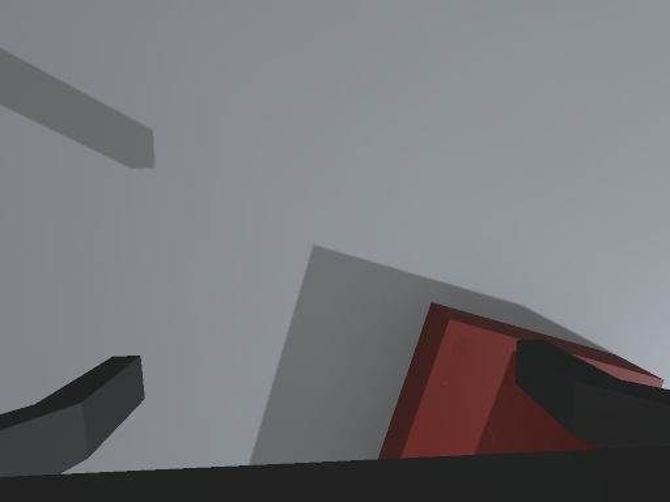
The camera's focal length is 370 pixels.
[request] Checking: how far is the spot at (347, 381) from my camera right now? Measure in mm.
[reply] 163 mm.
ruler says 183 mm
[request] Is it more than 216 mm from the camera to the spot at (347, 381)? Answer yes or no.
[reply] No.
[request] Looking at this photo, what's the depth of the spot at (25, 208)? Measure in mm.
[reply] 167 mm.
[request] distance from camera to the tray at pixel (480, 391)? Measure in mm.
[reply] 182 mm.
